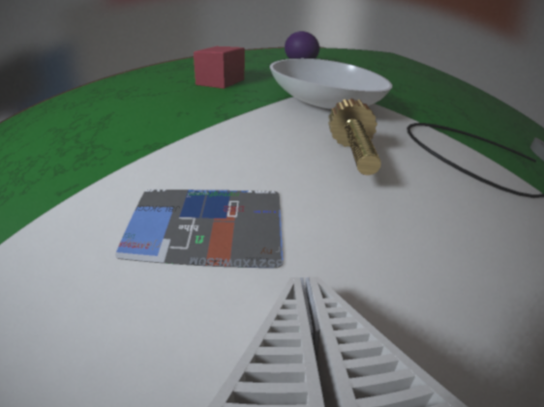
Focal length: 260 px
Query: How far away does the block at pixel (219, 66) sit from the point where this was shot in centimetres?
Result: 28.5
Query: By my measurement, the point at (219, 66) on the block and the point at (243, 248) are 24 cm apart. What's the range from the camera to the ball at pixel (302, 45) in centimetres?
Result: 36.2
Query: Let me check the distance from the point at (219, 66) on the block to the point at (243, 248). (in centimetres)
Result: 24
